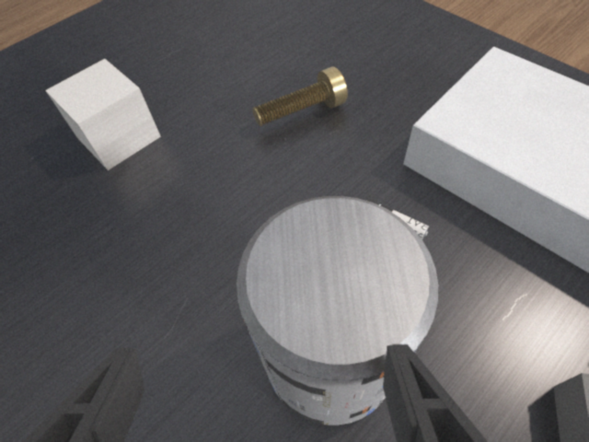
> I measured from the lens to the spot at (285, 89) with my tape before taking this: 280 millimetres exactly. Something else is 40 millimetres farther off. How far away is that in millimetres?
320 millimetres.
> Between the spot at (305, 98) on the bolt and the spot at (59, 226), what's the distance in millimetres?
155 millimetres.
